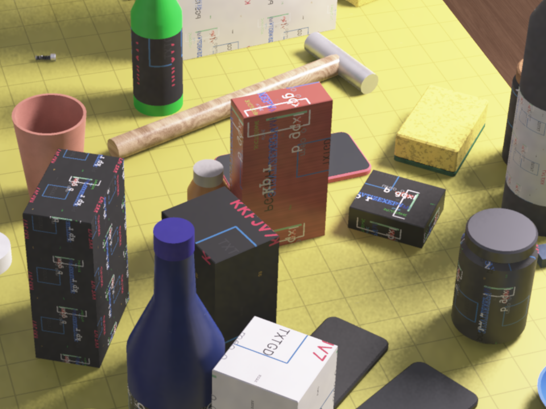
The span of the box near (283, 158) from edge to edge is 0.3 ft.
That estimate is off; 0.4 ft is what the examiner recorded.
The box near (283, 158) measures 0.4 ft across.
